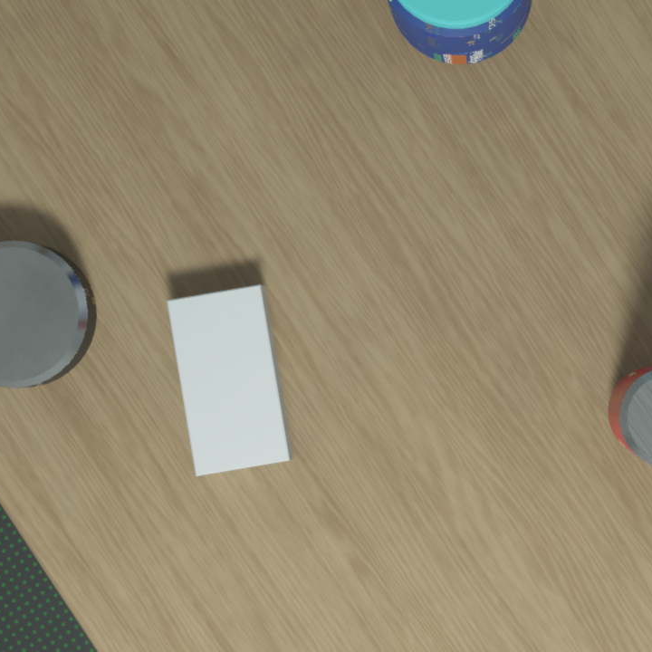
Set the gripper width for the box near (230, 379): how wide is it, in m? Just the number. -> 0.057
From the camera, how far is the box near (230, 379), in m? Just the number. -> 1.177
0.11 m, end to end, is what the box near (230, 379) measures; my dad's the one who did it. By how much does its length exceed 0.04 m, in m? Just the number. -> 0.07
